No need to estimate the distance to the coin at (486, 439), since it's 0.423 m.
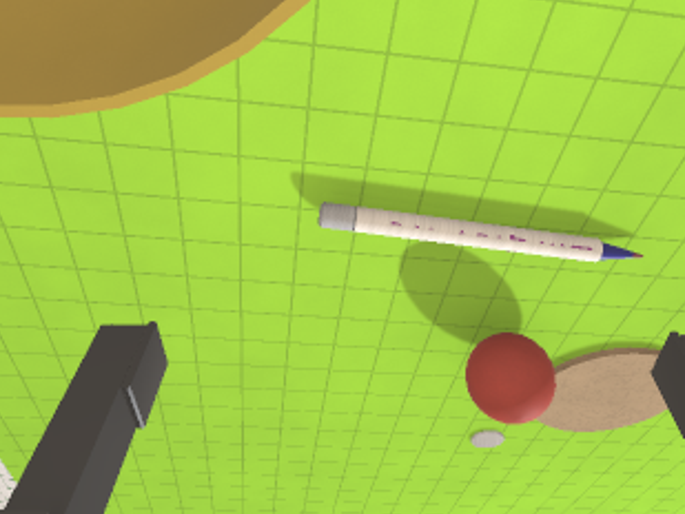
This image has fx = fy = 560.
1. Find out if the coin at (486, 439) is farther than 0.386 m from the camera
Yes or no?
Yes.
